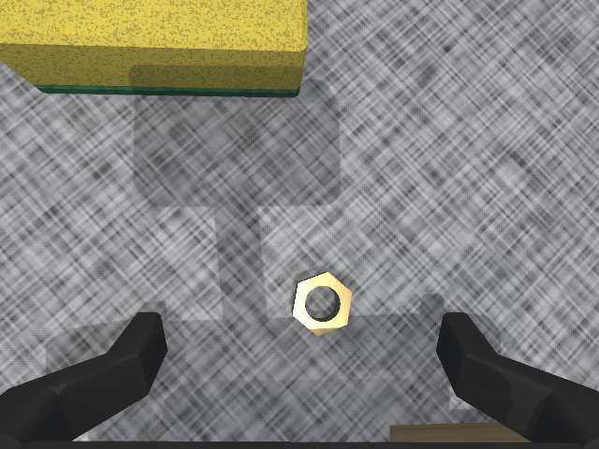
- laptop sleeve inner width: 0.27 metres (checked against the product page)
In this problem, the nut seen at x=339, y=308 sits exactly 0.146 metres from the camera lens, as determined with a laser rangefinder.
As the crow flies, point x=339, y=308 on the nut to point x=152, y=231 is 0.081 metres.
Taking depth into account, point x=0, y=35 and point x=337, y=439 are 0.184 metres apart.
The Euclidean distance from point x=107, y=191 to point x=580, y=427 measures 0.173 metres.
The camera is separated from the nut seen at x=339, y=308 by 0.146 metres.
